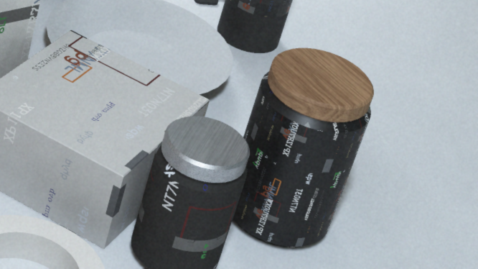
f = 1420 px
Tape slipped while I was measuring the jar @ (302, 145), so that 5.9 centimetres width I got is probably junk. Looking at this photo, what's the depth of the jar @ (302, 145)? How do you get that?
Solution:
Actual span ≈ 8.3 cm
Opposite edges: (245, 130), (351, 165)
Apparent span = √((351 - 245)² + (165 - 130)²) = 112 px
Depth = focal length · actual span / apparent span = 1420 · 8.3 / 112 = 105.2 cm
